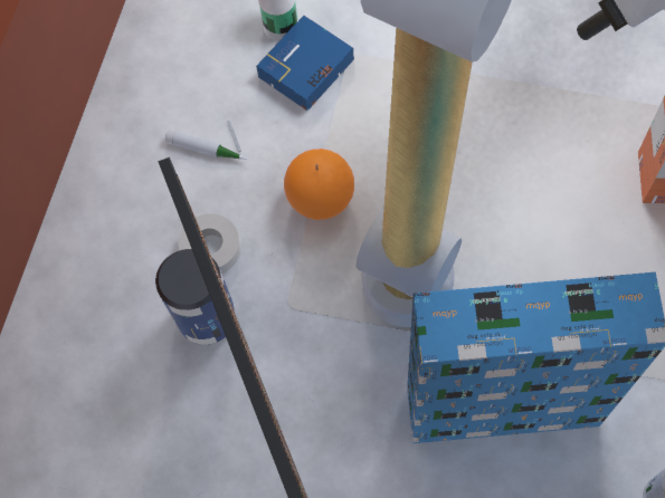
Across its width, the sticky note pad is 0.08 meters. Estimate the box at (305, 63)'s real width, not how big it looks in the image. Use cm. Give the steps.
Depth ≈ 124.7 cm
Opposite edges: (280, 40), (330, 85)
Apparent size = √((330 − 280)² + (85 − 40)²) = 67 px
Focal length ≈ 1050 px
True size = depth × apparent size / focal length = 124.7 × 67 / 1050 = 8.0 cm
